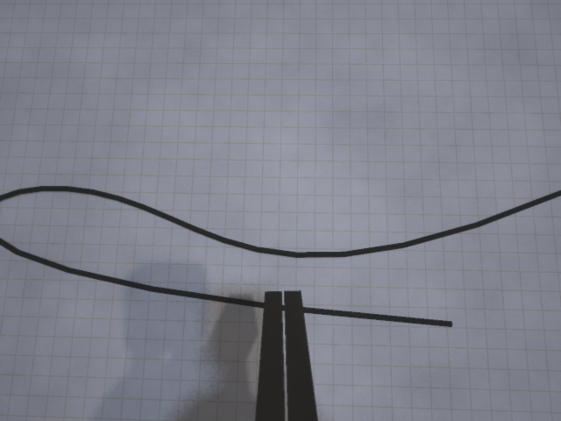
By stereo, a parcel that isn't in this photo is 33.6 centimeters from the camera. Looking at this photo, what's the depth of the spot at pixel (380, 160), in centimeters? around 20.9 centimeters
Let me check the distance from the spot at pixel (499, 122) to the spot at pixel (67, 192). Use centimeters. around 26.8 centimeters
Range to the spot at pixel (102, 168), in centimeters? around 21.3 centimeters
